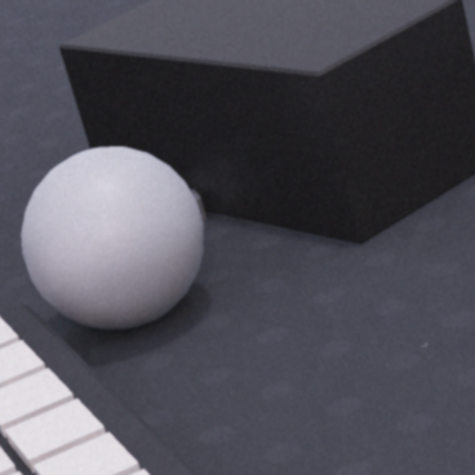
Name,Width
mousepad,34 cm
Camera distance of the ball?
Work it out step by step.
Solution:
Physical size ~ 4.2 cm
Edges: (22, 238), (203, 238)
Apparent size = 203 - 22 = 181 px
Focal length ~ 1840 px
Distance from the camera = focal length * physical size / apparent size = 1840 * 4.2 / 181 = 42.7 cm
